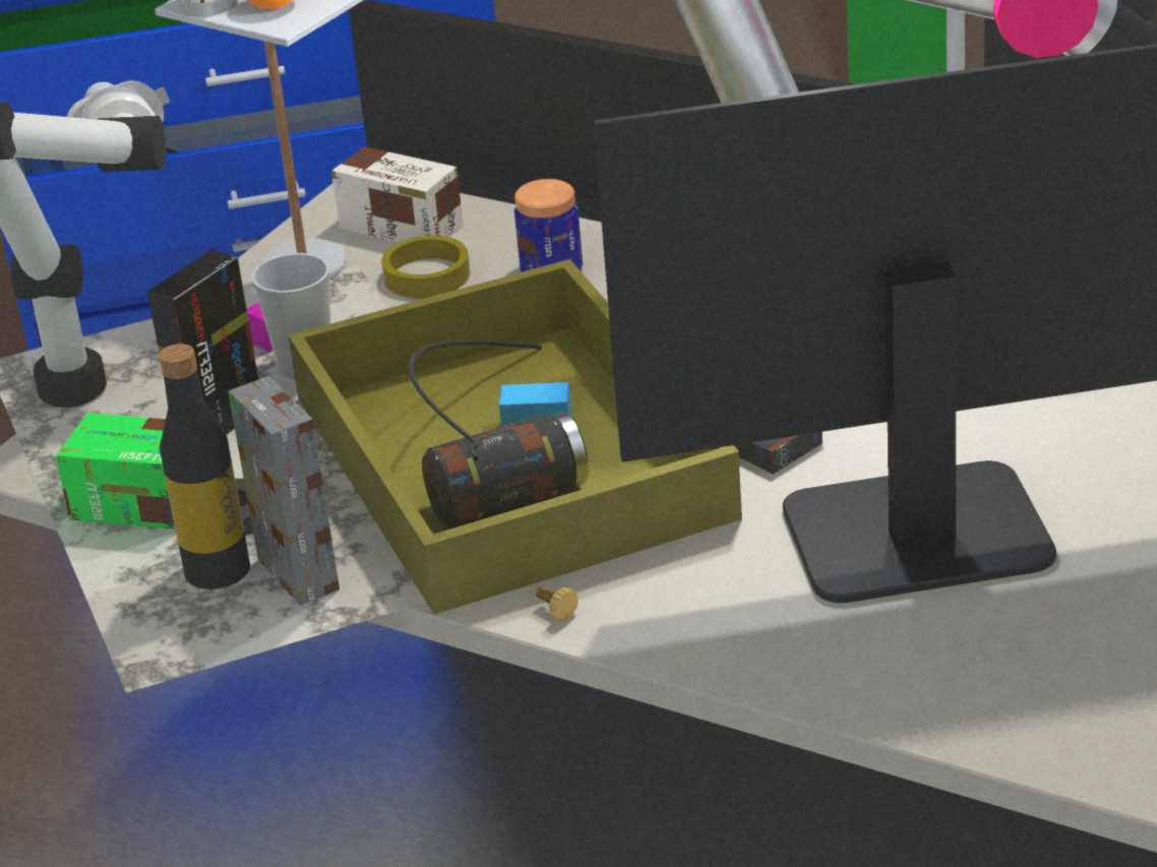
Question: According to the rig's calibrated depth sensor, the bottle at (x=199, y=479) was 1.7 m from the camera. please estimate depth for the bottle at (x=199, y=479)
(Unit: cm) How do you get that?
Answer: Depth ≈ 170.0 cm (given)
So the depth is 170.0 cm.
